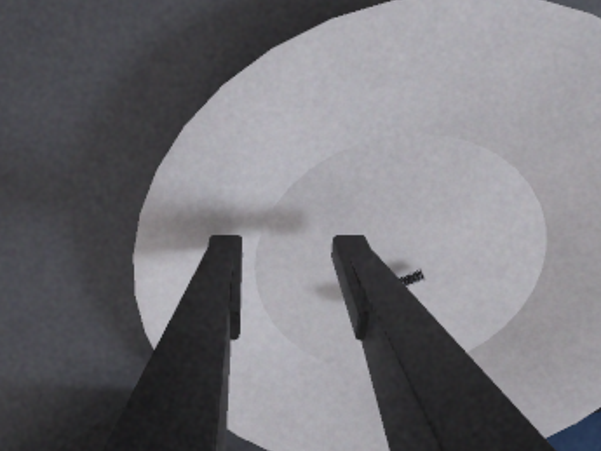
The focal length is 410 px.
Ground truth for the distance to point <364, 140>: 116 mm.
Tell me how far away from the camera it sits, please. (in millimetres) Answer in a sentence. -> The depth is 116 mm.
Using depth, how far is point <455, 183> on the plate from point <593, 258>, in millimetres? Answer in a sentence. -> It comes to 48 mm.
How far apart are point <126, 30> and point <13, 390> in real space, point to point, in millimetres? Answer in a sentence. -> It comes to 152 mm.
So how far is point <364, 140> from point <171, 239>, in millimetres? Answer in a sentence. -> I get 61 mm.
